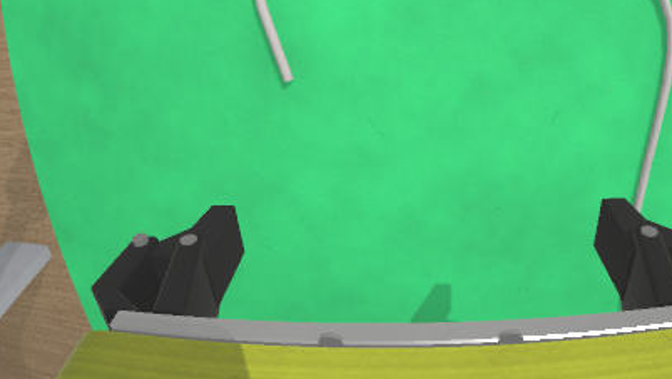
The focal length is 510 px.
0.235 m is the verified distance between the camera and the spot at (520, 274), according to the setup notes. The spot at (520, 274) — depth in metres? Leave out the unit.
0.235
